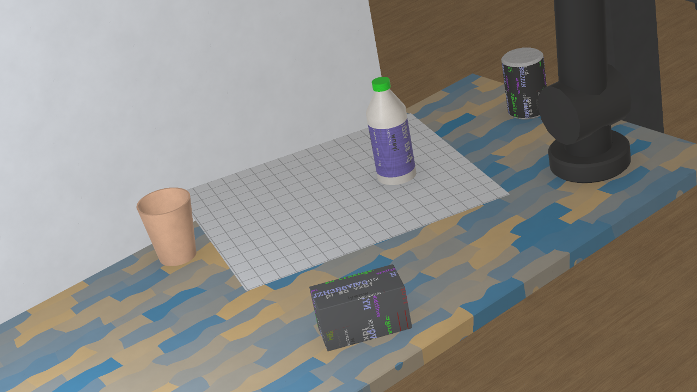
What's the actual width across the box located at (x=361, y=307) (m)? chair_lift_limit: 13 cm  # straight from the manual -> Roughly 0.13 meters
